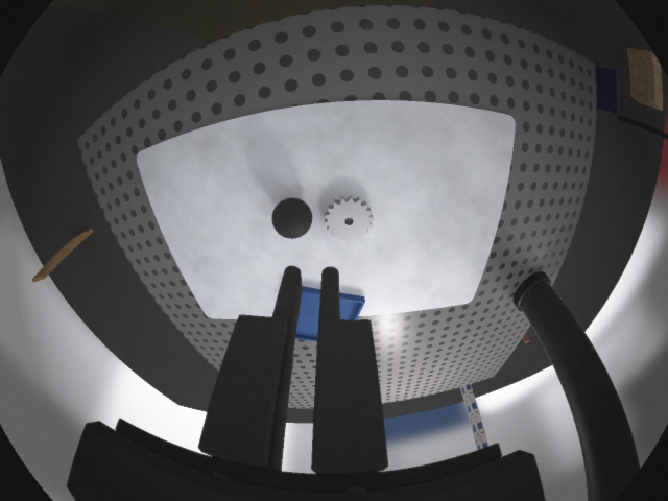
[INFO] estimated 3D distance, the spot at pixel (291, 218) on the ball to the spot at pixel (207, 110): 15.3 centimetres
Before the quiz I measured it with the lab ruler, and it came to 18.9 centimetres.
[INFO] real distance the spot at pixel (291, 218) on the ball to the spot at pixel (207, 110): 18.9 centimetres
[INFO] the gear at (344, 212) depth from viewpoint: 30.8 centimetres
